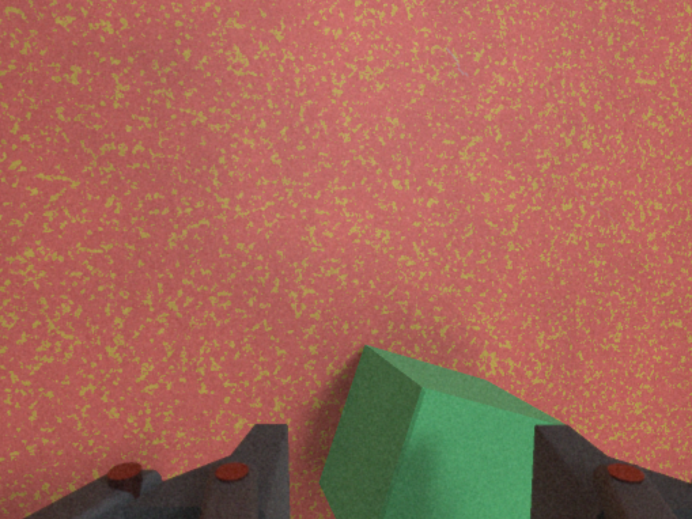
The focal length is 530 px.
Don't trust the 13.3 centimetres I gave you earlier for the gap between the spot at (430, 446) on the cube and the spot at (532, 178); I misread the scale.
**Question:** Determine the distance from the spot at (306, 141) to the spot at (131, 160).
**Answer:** 4.7 centimetres.

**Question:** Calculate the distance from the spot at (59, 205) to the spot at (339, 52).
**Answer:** 8.6 centimetres.

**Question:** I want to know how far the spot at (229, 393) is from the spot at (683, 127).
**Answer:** 17.8 centimetres.

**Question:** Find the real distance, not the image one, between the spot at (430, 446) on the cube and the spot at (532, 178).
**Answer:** 9.5 centimetres.

